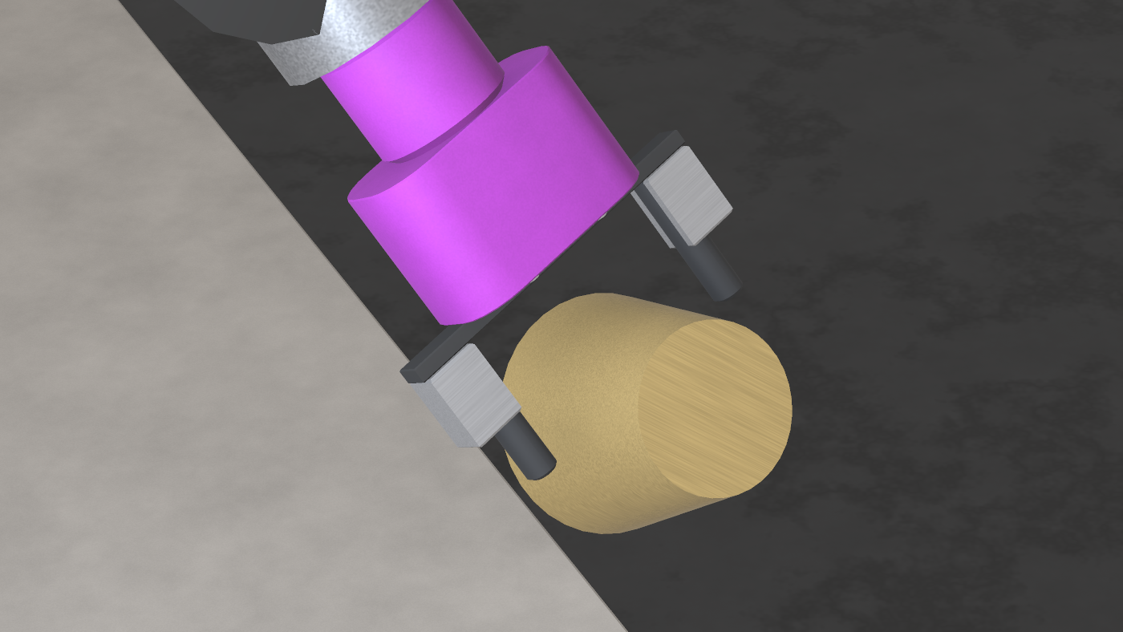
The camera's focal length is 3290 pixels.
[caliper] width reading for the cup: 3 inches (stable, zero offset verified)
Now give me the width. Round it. 3 inches
